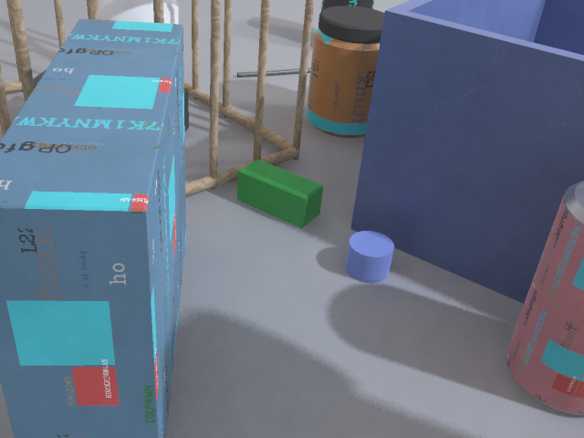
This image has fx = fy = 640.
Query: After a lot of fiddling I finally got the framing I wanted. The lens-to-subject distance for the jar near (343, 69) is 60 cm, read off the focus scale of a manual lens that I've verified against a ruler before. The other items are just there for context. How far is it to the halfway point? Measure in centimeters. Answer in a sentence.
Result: That comes to 30 cm.
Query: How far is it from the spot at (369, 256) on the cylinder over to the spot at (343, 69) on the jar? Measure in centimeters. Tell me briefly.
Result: 23 cm
